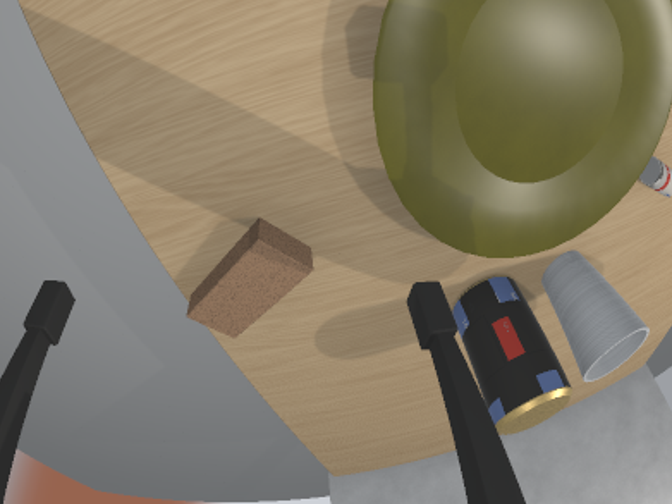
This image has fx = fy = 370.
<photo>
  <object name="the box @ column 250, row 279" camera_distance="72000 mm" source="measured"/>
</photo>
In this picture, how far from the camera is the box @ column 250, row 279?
Roughly 238 mm. The 72000 mm figure must have the wrong number or unit.
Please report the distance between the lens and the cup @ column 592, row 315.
253 mm.
